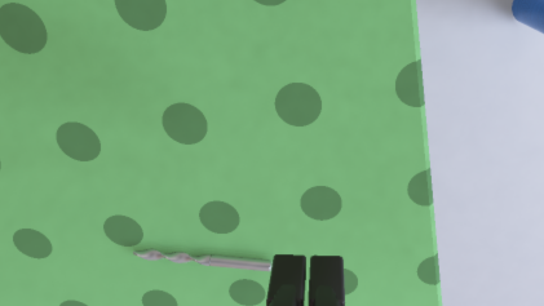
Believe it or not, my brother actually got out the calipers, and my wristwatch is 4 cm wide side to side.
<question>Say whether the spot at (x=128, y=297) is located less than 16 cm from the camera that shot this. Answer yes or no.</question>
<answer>No.</answer>
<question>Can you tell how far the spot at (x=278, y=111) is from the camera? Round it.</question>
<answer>16 cm.</answer>
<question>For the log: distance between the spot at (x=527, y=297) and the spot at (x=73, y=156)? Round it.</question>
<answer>156 cm.</answer>
